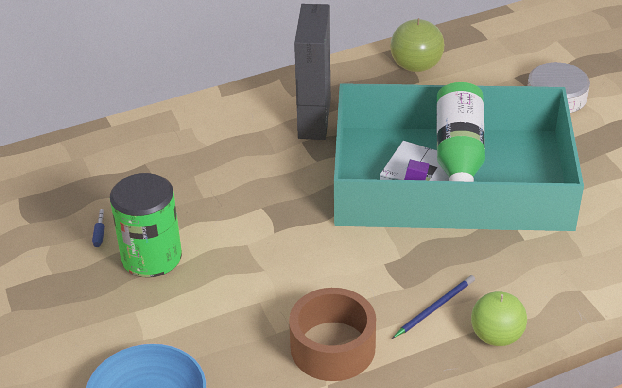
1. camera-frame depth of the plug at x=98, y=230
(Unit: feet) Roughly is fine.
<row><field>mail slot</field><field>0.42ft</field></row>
Approximately 5ft.
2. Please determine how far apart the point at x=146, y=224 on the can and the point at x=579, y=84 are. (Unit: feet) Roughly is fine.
Approximately 2ft.
